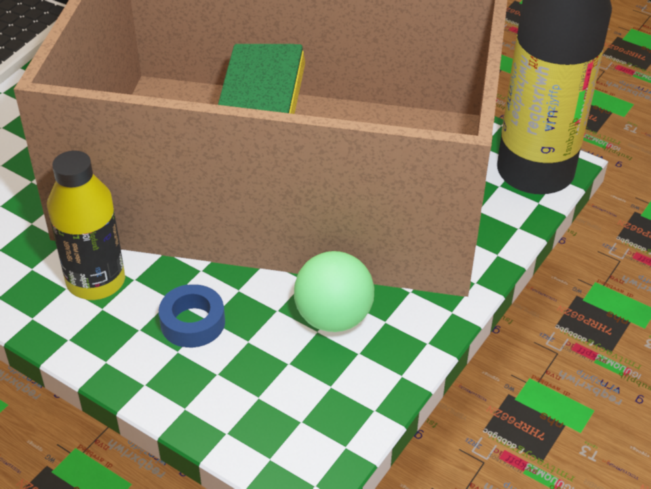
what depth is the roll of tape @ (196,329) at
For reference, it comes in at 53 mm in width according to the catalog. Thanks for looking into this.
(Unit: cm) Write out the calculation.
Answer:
Physical span = 5.3 cm (your figure)
Endpoints: (159, 320), (224, 312)
Apparent span = sqrt((224 - 159)^2 + (320 - 312)^2) = 65 px
Focal length ≈ 1090 px
Distance = focal length * physical span / apparent span = 1090 * 5.3 / 65 = 88.9 cm
